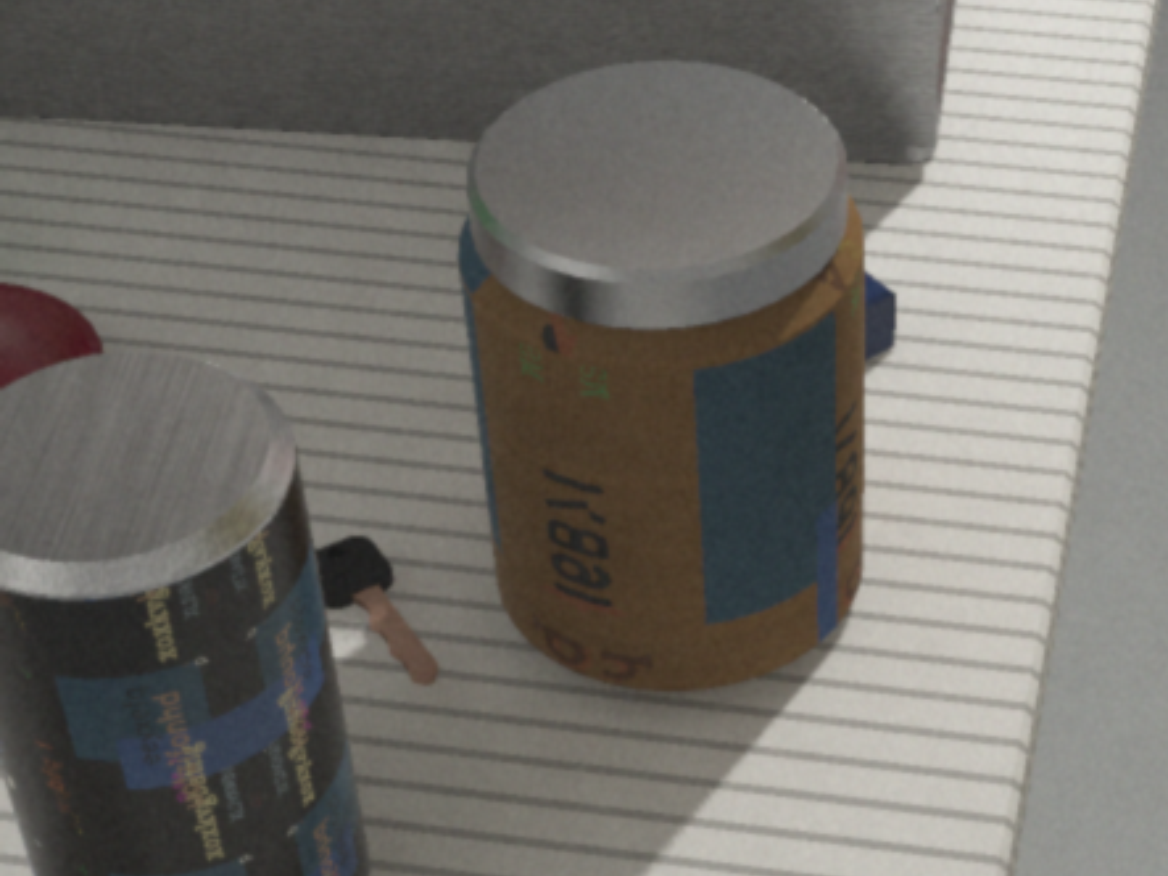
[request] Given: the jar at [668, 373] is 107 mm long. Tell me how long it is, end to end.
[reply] 107 mm
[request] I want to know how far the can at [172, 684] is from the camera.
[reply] 393 mm
